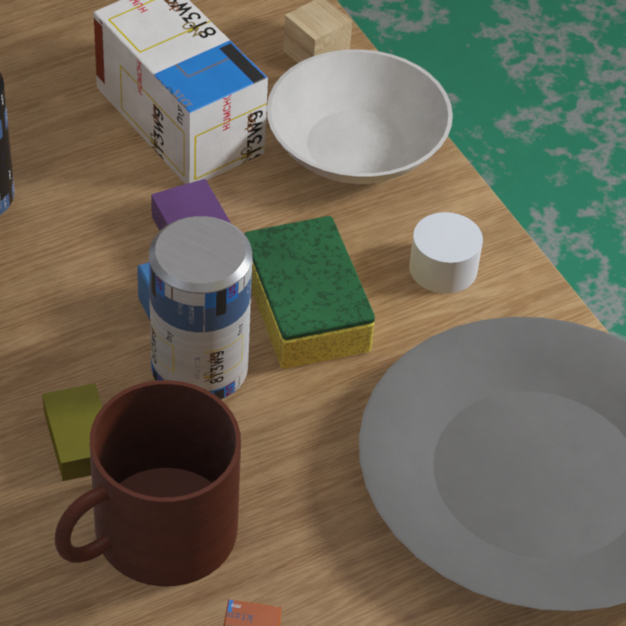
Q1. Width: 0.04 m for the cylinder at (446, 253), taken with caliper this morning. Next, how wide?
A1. 0.04 m

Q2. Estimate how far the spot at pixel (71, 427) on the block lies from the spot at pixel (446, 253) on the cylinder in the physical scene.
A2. 0.25 m

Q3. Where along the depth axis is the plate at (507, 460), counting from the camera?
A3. 1.06 m

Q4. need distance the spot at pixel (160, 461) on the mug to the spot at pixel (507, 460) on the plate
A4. 0.19 m

